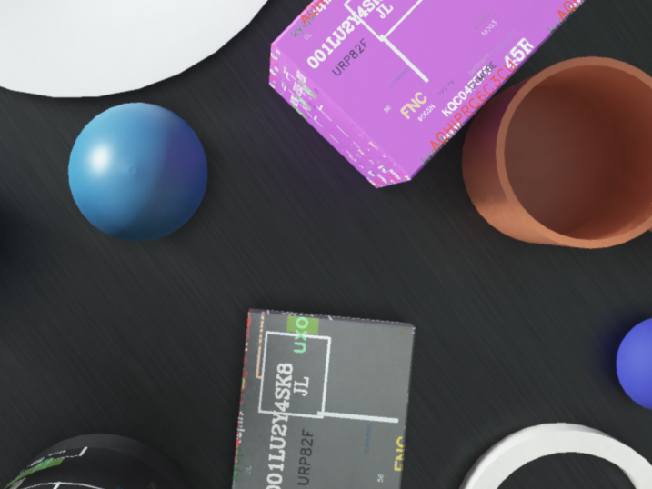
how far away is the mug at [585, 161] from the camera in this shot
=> 26.5 inches
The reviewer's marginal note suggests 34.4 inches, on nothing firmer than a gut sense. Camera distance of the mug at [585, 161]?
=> 26.5 inches
